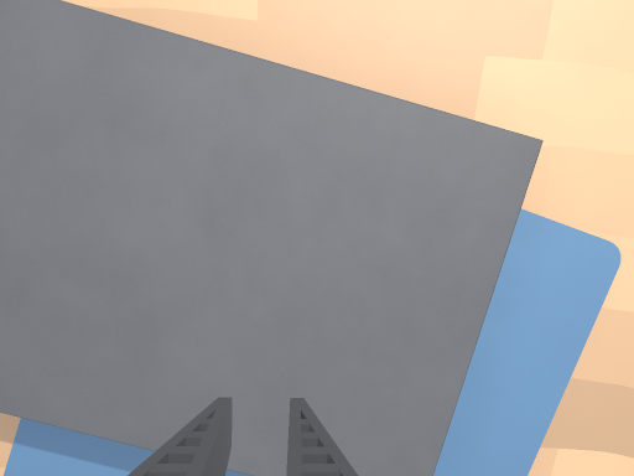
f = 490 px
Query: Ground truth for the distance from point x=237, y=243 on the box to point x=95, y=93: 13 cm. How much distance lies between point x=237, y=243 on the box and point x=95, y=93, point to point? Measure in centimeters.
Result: 13 cm
